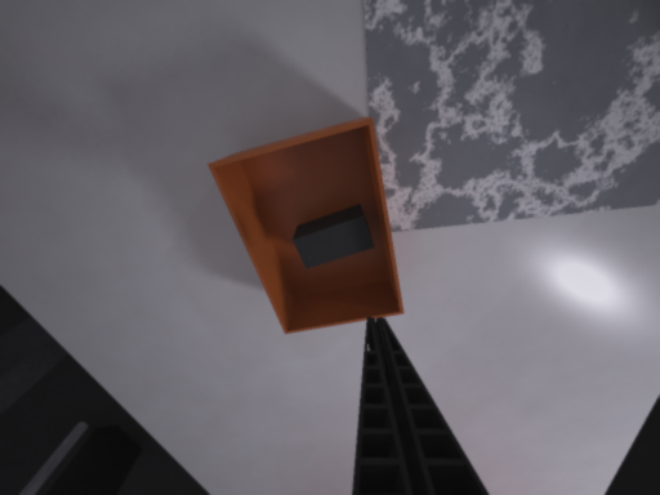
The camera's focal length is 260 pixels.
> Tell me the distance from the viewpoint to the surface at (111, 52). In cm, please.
17.7
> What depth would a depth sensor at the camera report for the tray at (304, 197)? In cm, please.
21.8
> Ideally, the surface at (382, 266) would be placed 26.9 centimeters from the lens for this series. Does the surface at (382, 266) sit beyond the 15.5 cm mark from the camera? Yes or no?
Yes
